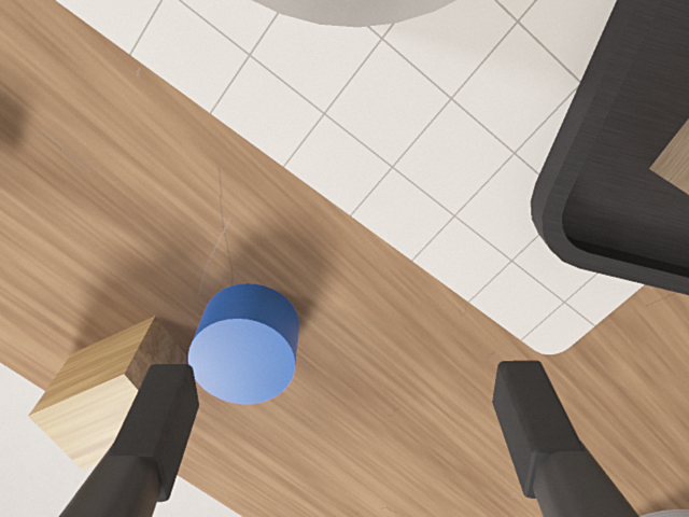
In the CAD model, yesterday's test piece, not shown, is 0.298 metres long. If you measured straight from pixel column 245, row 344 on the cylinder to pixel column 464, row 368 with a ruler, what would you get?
0.1 metres
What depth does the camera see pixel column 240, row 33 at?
0.184 metres
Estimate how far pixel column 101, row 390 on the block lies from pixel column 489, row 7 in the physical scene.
0.19 metres
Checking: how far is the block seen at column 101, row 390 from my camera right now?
0.206 metres
